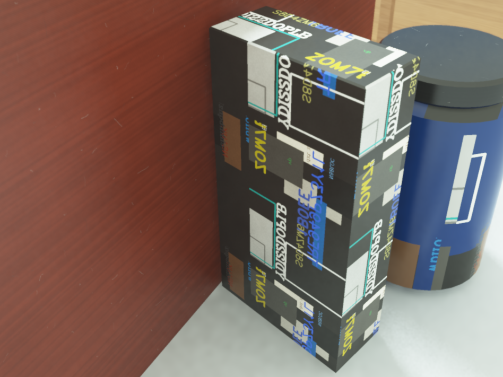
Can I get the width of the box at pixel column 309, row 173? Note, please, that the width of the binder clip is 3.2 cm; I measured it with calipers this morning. Roughly 9.6 cm
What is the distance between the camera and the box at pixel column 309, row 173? Roughly 27.1 cm
